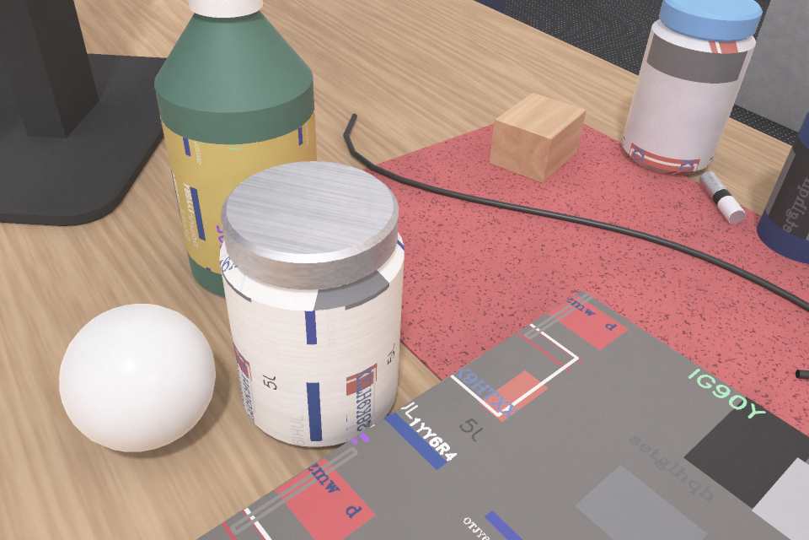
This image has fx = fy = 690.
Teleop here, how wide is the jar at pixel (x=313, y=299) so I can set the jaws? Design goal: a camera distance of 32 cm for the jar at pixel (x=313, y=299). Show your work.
Distance from the camera: about 25.2 cm
Opposite edges: (226, 300), (401, 307)
Size in the image = sqrt((401 - 226)^2 + (307 - 300)^2) = 175 px
Physical size = distance from the camera * size in the image / focal length = 25.2 * 175 / 690 = 6.4 cm
